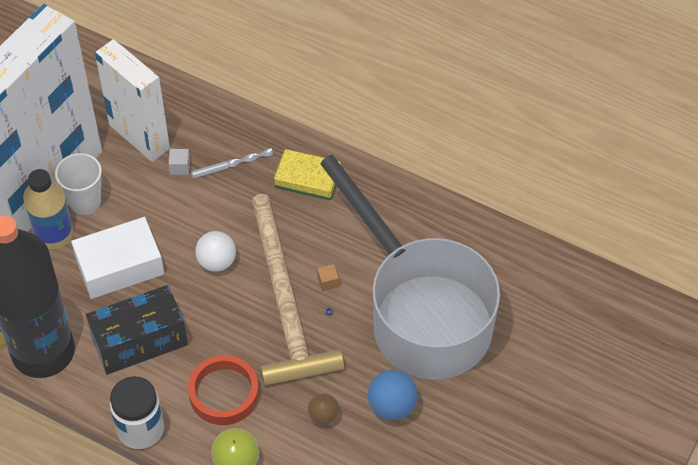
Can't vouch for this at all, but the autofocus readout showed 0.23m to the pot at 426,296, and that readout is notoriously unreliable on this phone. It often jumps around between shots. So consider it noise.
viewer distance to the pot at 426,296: 2.33m
